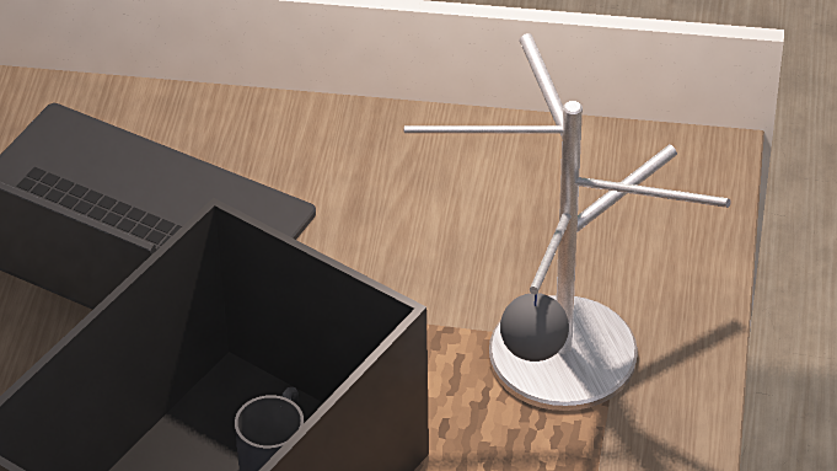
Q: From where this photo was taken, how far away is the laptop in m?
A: 2.96 meters.
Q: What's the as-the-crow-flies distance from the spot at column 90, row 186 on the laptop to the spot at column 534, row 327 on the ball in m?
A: 0.65 meters.
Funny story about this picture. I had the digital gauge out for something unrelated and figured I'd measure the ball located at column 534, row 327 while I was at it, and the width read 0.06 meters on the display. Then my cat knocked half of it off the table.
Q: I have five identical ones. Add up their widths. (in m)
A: 0.3 meters.
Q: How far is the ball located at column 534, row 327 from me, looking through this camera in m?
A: 2.36 meters.
